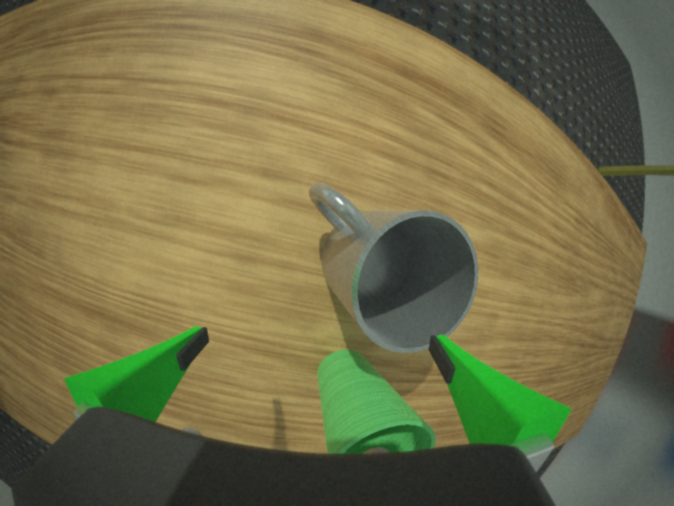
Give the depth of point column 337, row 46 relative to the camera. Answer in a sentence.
Point column 337, row 46 sits 19.2 cm from the camera.

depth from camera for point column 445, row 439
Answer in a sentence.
Point column 445, row 439 has a depth from the camera of 29 cm.

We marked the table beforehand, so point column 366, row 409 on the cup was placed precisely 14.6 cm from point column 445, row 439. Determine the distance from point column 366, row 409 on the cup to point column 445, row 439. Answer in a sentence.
The straight-line distance between point column 366, row 409 on the cup and point column 445, row 439 is 14.6 cm.

